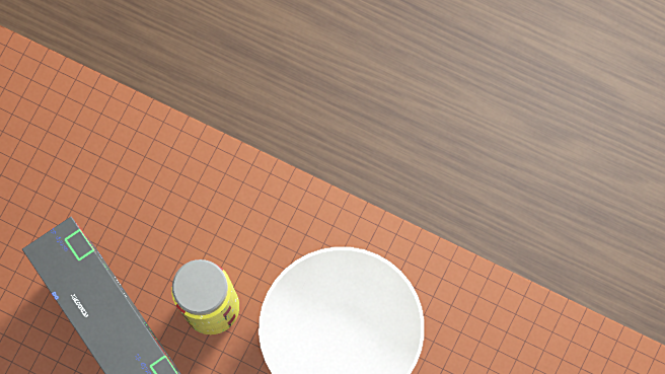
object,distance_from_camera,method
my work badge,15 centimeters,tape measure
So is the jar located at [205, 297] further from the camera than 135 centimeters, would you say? Yep.
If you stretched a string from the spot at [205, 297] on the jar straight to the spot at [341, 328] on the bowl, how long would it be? About 18 centimeters, straight-line.
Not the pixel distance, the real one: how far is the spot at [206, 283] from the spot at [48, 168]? Roughly 28 centimeters.
